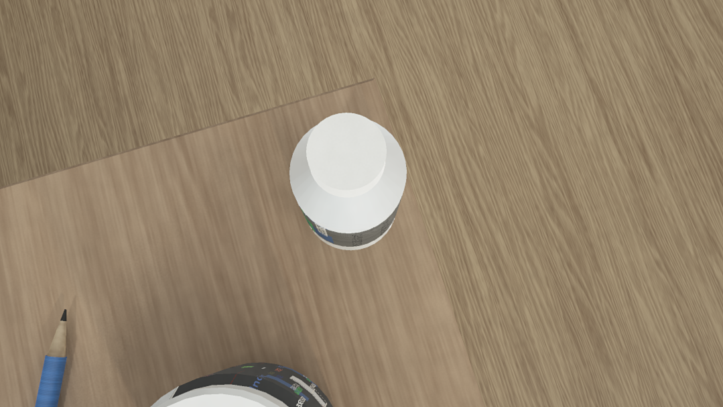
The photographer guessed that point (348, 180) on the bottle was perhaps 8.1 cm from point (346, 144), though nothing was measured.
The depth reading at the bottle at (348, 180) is 22.1 cm.
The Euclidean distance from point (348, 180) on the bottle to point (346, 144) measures 1.4 cm.
